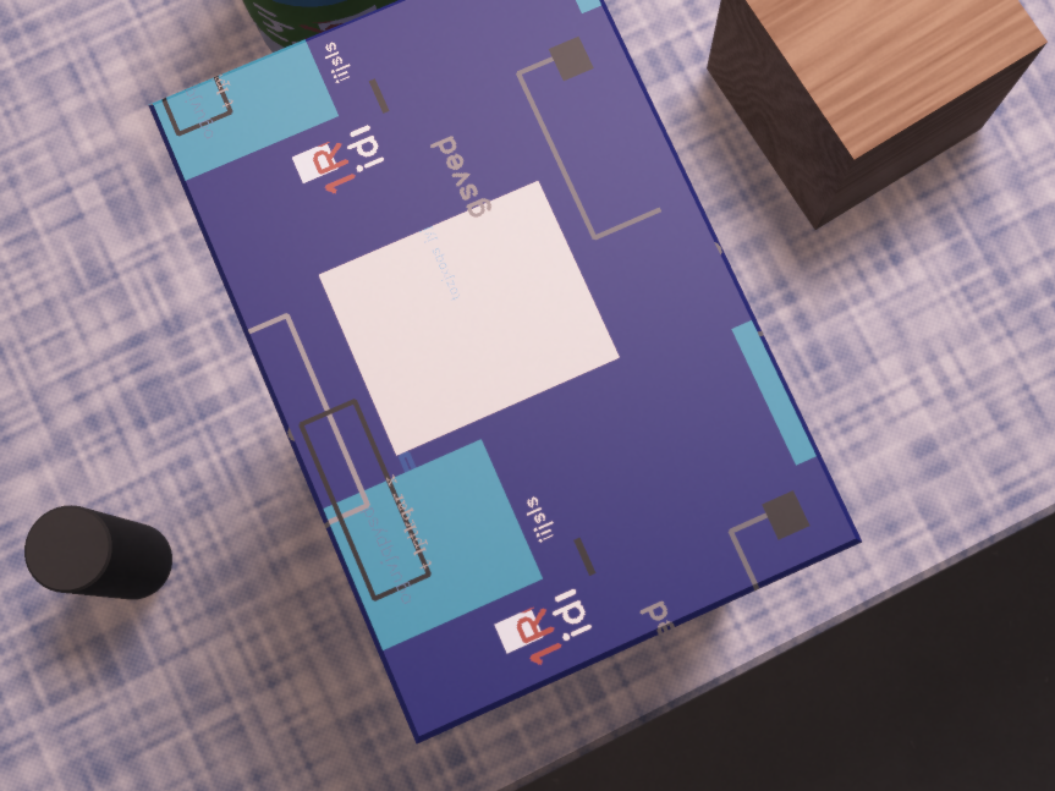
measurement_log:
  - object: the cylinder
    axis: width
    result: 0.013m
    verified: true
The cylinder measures 0.013m across.
